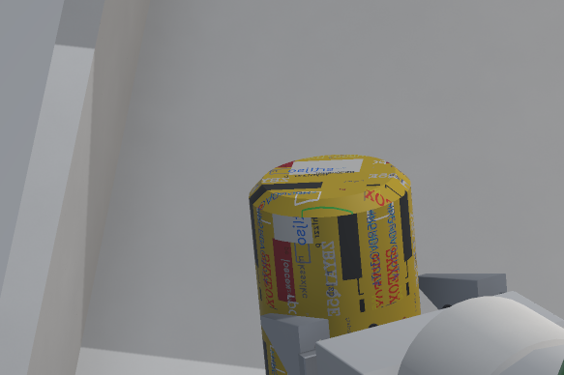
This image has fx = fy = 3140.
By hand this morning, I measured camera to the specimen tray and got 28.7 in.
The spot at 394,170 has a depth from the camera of 52.1 in.
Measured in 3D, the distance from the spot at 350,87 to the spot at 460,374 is 20 in.
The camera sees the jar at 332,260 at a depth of 51.1 in.
